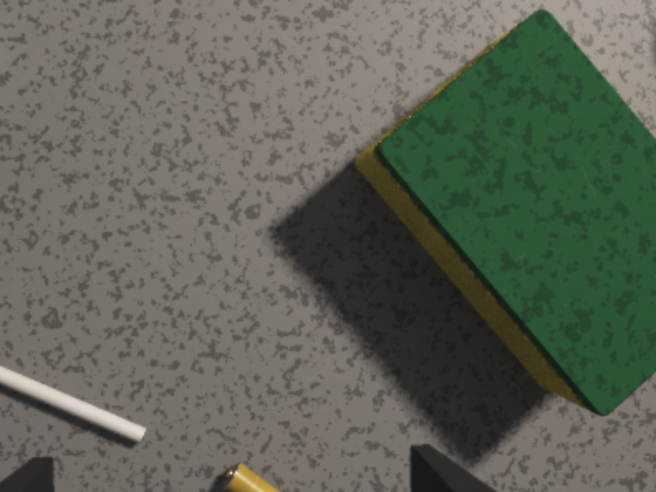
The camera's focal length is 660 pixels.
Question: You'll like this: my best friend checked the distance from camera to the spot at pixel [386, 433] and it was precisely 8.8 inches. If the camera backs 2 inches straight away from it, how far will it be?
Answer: 10.8 inches

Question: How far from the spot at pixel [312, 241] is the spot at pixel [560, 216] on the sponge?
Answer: ~3 inches

